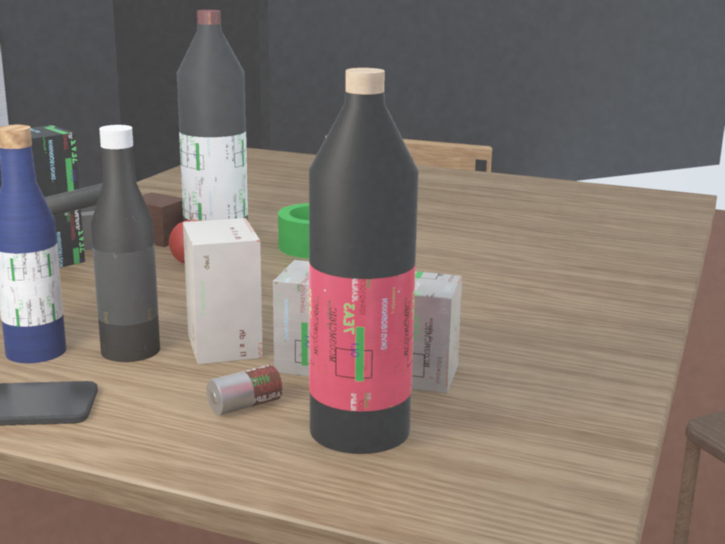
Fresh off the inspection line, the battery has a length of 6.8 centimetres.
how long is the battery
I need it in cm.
6.8 centimetres

